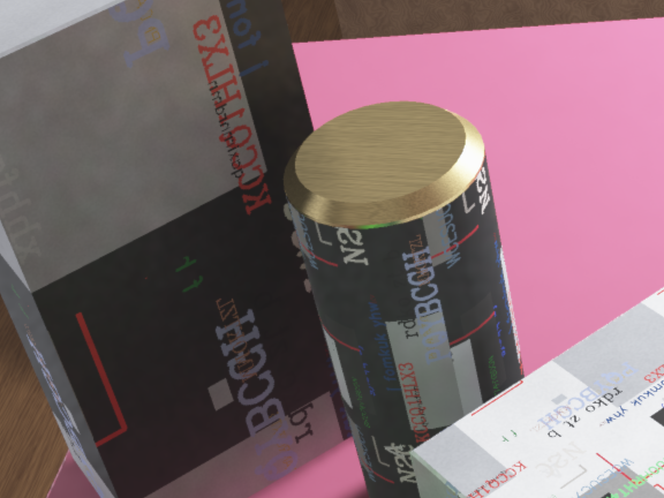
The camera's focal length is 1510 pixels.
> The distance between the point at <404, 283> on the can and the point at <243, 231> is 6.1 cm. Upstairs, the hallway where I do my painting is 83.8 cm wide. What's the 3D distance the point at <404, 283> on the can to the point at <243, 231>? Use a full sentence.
The vector from the point at <404, 283> on the can to the point at <243, 231> has a length of 6.1 cm.
